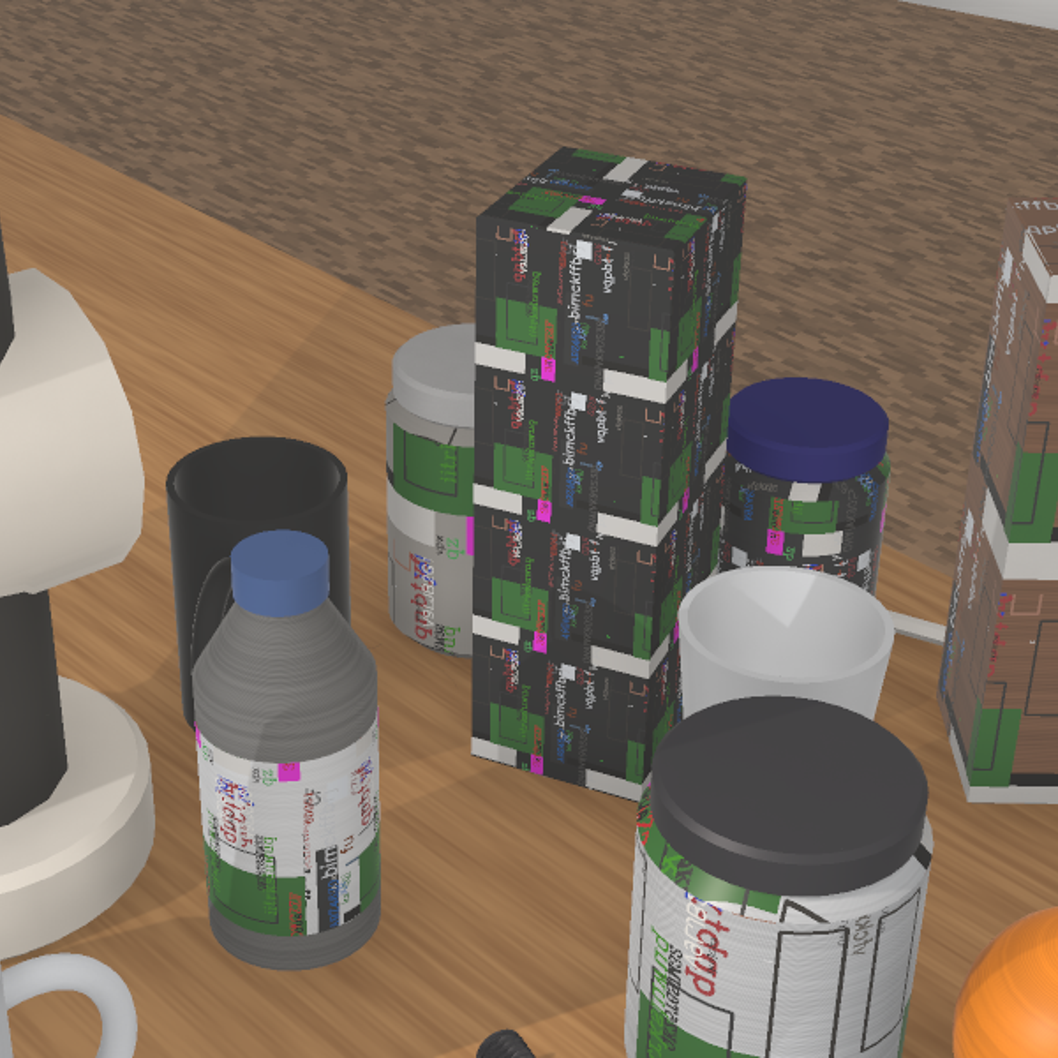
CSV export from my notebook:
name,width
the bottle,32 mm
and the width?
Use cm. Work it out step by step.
True span = 3.2 cm, as given
So the width is 3.2 cm.
